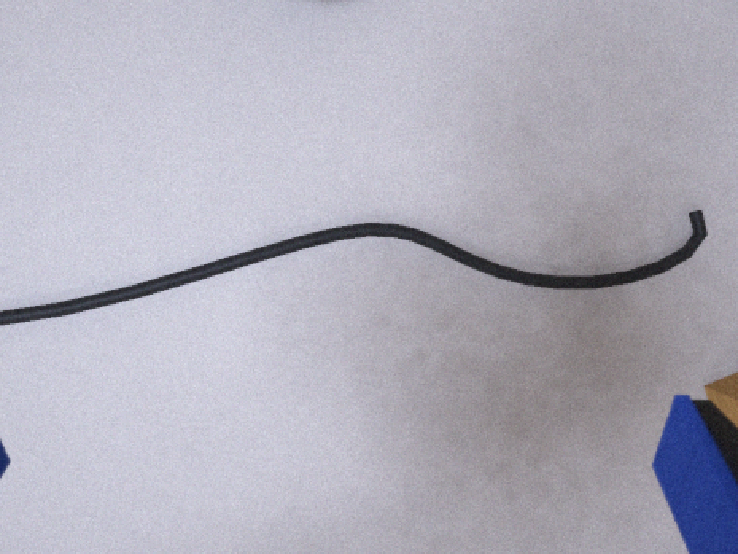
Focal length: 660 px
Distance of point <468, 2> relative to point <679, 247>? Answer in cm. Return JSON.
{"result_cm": 16.7}

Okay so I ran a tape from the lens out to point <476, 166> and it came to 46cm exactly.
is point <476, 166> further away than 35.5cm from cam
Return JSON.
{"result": true}

